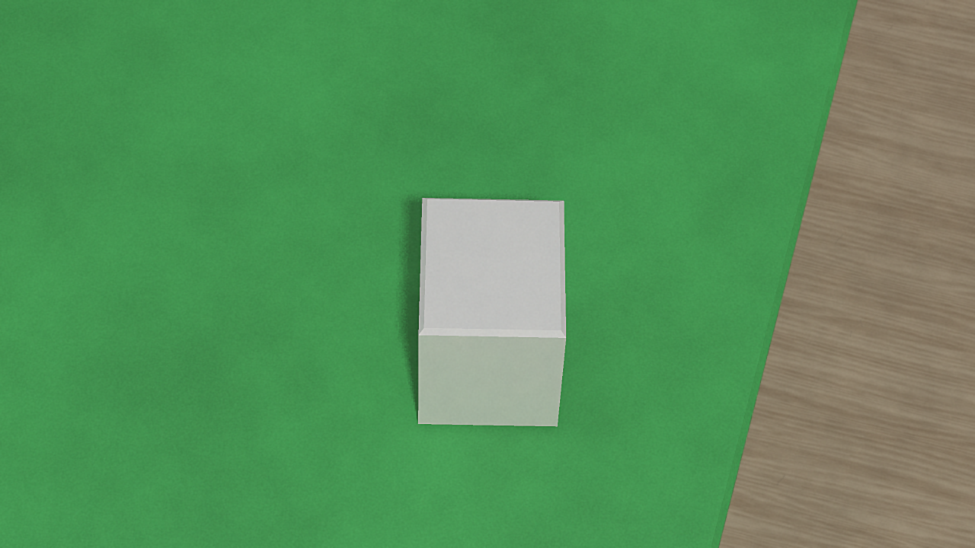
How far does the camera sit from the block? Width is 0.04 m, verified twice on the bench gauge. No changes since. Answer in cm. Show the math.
Actual size = 4.0 cm, as given
Opposite edges: (419, 310), (565, 313)
Size in pixels = √((565 - 419)² + (313 - 310)²) = 146 px
Focal length ≈ 2300 px
Depth = focal length · actual size / size in pixels = 2300 · 4.0 / 146 = 63.0 cm
